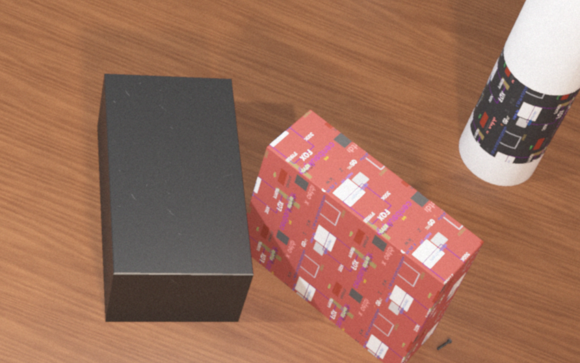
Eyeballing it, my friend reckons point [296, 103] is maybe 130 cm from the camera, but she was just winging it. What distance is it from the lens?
Roughly 150 cm.
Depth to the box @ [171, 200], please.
Roughly 129 cm.
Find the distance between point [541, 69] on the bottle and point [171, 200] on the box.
Roughly 38 cm.
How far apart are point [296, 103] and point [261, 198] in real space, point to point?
Roughly 23 cm.
